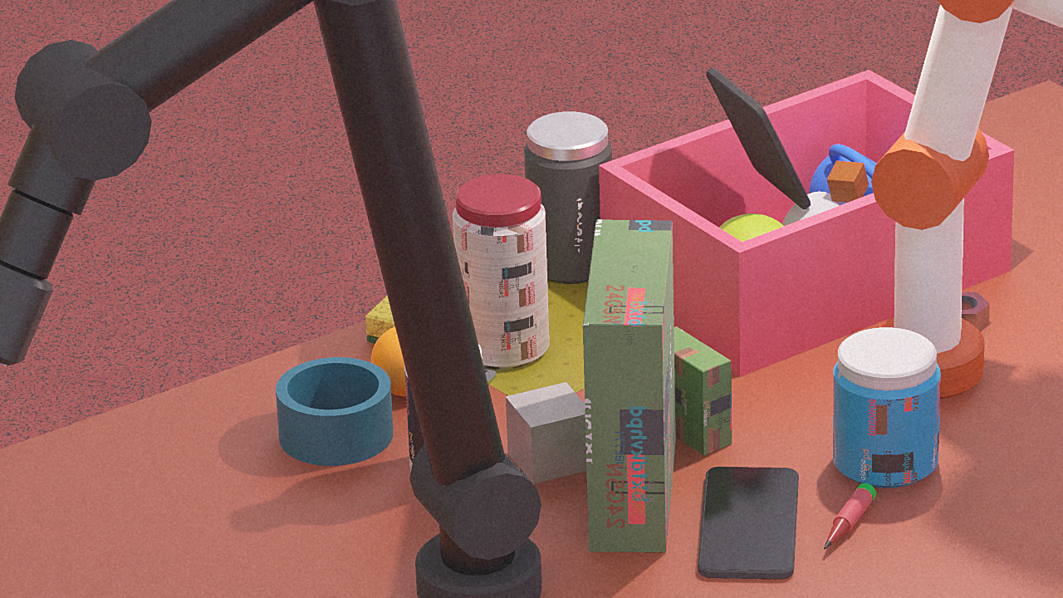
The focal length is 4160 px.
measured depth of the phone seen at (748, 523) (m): 3.31
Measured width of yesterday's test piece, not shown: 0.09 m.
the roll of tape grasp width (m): 0.09
